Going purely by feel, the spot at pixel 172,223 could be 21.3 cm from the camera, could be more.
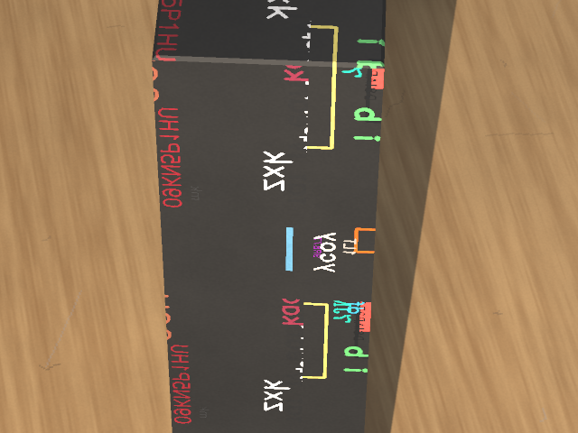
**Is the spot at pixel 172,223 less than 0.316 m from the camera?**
no

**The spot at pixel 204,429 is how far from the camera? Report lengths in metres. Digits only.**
0.631

